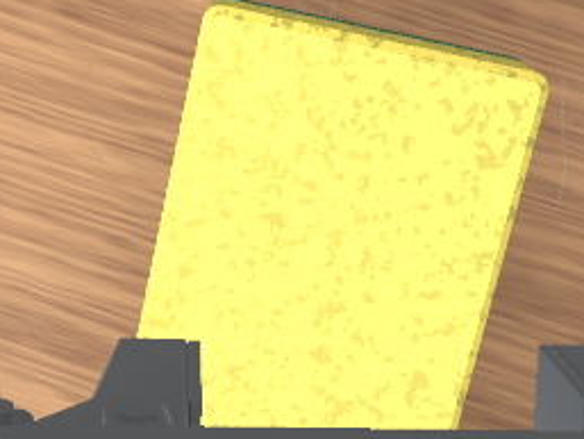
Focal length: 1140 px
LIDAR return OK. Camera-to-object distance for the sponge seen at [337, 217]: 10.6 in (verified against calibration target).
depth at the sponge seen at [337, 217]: 10.6 in.
